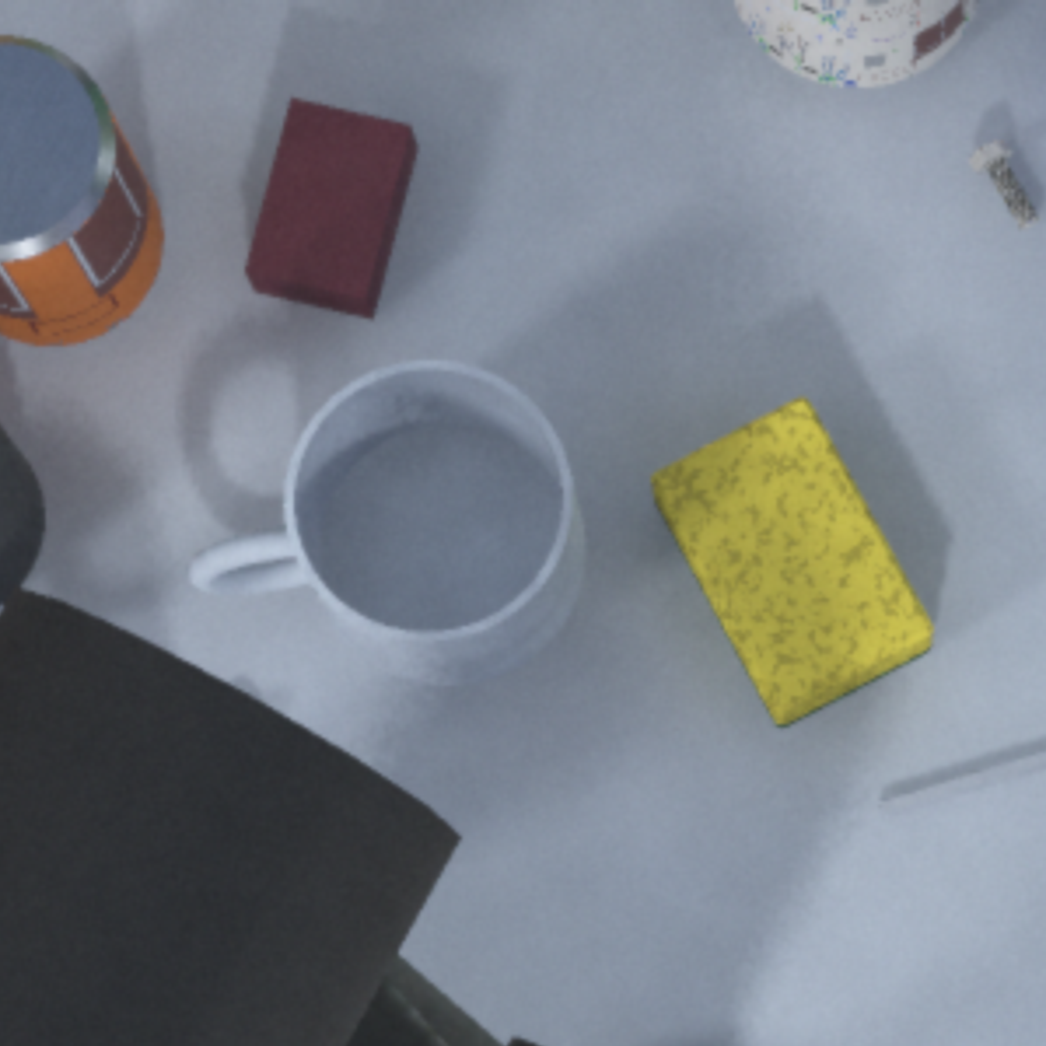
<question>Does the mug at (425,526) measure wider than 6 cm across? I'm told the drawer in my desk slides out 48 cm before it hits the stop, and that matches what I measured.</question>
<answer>yes</answer>
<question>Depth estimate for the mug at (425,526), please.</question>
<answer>About 147 cm.</answer>
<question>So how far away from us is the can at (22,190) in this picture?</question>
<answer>It's about 138 cm away.</answer>
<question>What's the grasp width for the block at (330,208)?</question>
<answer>About 4 cm across.</answer>
